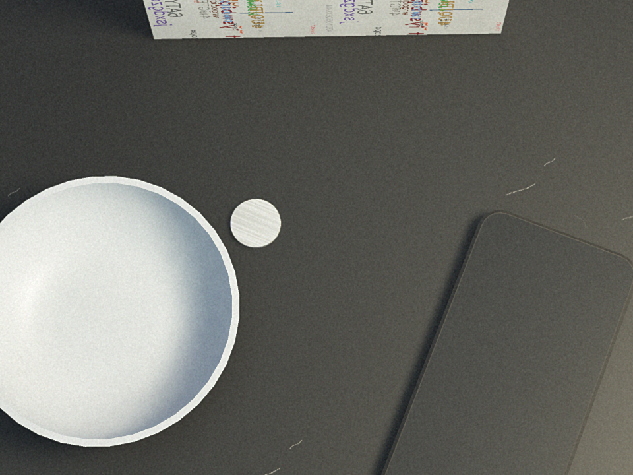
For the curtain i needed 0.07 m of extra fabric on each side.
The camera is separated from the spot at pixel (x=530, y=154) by 0.74 m.
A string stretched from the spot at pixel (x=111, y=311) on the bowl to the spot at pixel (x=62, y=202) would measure 0.05 m.
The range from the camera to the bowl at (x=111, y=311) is 0.72 m.
